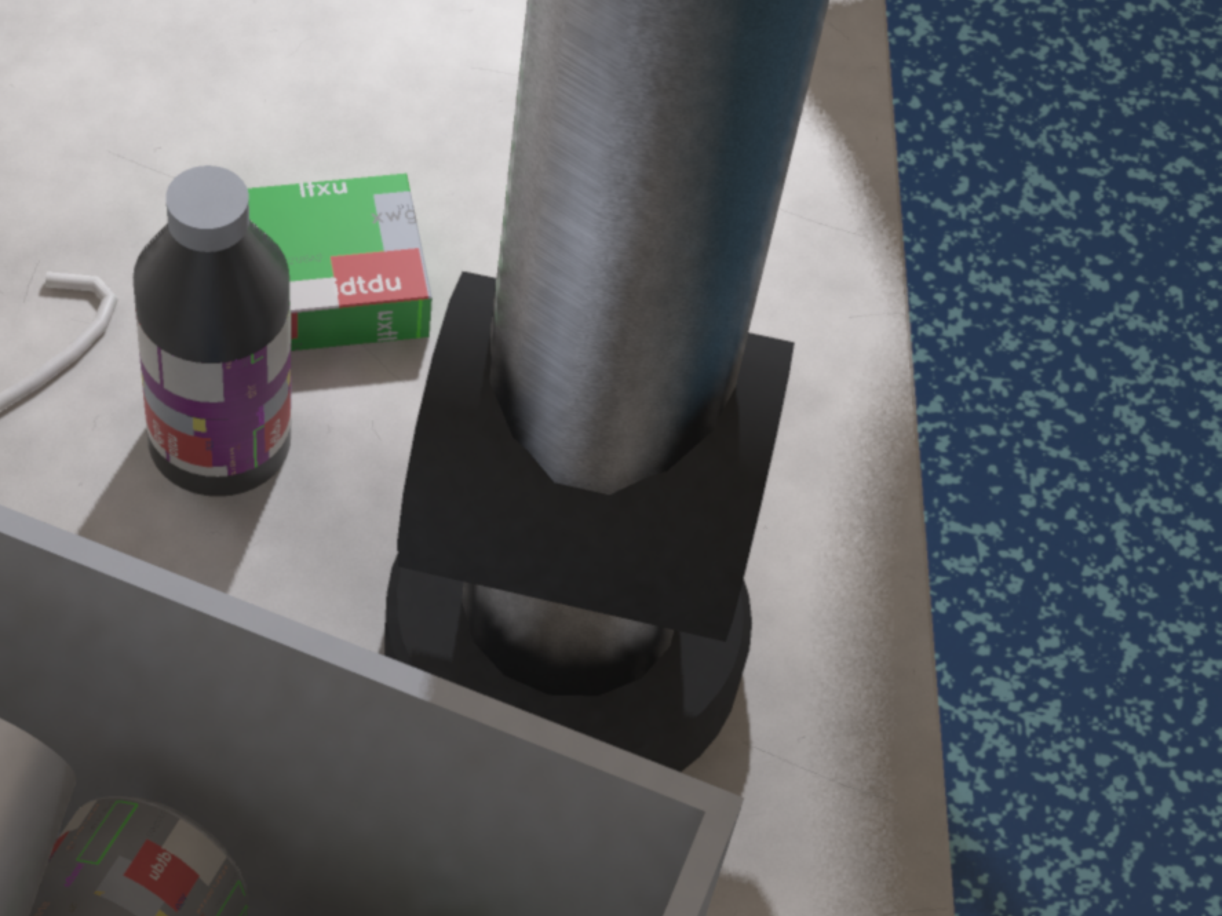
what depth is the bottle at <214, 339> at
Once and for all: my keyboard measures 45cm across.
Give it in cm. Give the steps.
True span ≈ 5.7 cm
Opposite edges: (138, 335), (290, 326)
Span in pixels = √((290 - 138)² + (335 - 326)²) = 152 px
Focal length ≈ 2460 px
Depth = focal length · true span / span in pixels = 2460 · 5.7 / 152 = 92.2 cm
